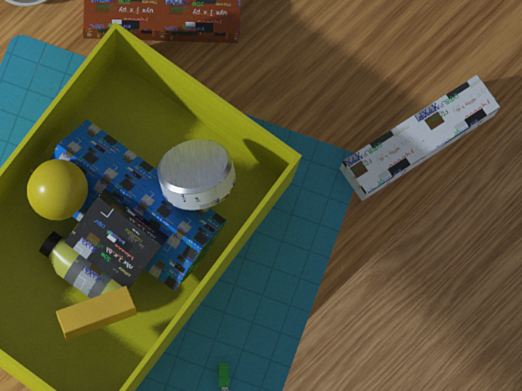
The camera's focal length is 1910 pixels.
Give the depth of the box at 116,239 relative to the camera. 212 cm
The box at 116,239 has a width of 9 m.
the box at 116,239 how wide It looks closer to 9 cm, so I'd double-check that 9 m.
